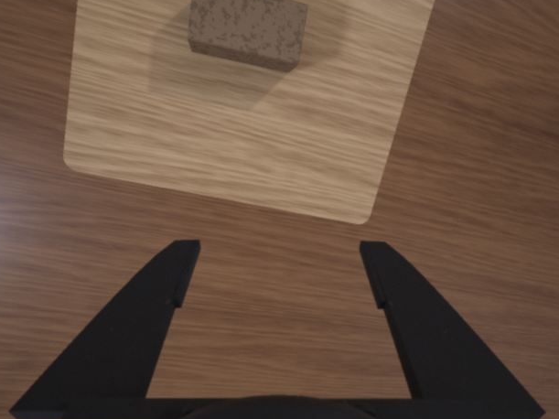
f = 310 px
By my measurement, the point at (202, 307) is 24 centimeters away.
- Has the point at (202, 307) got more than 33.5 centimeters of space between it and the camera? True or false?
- False.
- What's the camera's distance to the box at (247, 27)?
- 17.2 centimeters.
